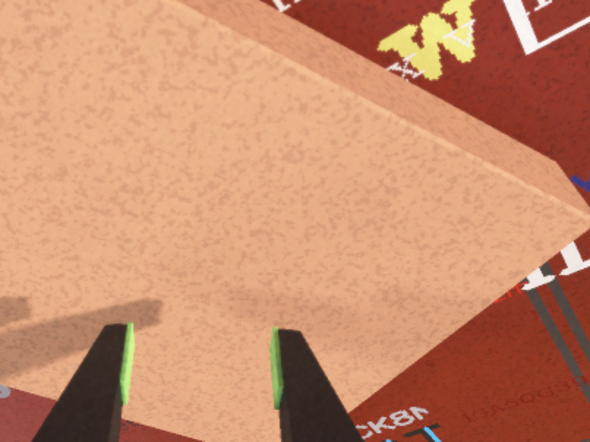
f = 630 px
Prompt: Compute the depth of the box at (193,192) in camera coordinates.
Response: 5.3 inches

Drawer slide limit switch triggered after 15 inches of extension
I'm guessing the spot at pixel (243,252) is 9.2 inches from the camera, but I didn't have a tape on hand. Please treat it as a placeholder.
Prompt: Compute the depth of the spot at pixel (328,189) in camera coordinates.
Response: 5.5 inches

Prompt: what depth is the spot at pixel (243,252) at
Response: 5.9 inches

